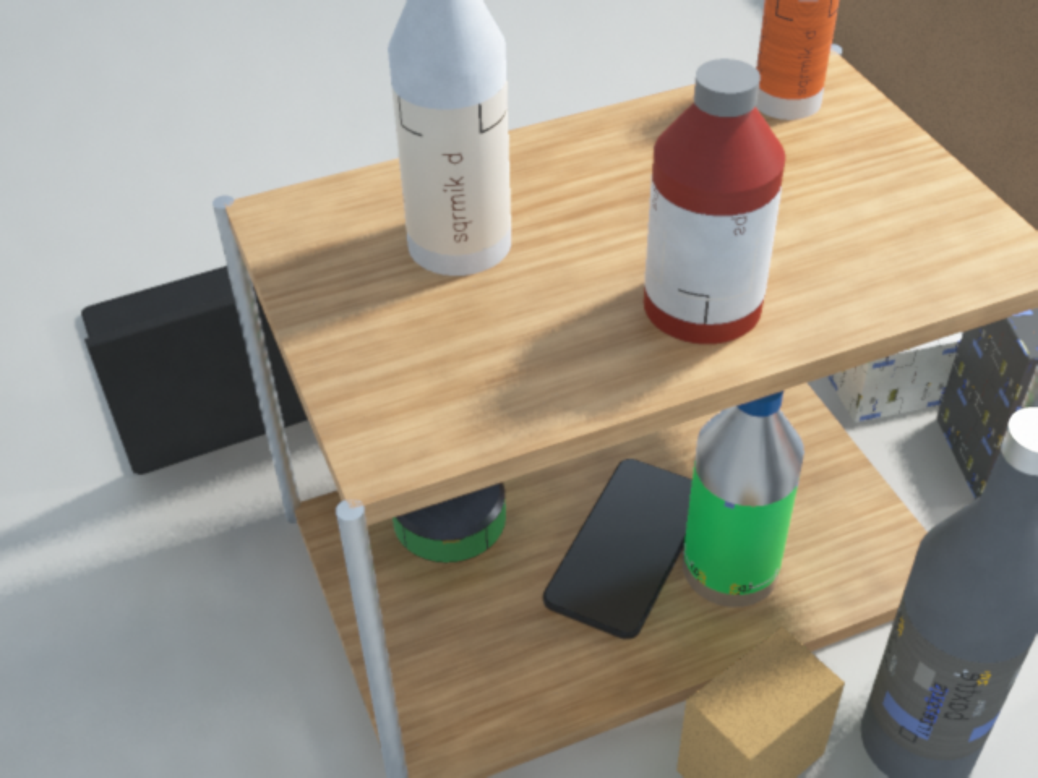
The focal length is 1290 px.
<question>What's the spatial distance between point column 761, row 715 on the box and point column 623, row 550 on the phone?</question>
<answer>About 19.9 cm apart.</answer>
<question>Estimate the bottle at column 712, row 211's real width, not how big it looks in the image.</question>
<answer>About 6.2 cm across.</answer>
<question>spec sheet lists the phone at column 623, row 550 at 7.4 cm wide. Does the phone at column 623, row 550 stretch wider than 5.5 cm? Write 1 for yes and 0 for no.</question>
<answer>1</answer>
